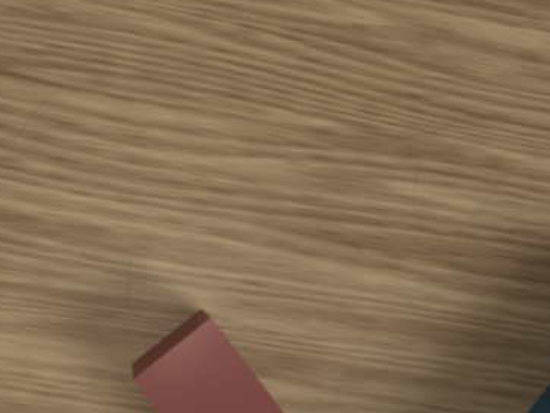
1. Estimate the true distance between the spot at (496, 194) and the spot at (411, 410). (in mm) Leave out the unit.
80
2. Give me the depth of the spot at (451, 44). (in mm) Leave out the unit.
278
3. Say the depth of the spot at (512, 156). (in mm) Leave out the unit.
281
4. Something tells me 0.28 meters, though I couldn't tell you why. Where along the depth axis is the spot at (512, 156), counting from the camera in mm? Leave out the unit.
281
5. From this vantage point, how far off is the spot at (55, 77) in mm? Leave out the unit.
251
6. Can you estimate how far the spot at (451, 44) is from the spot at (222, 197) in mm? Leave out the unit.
98
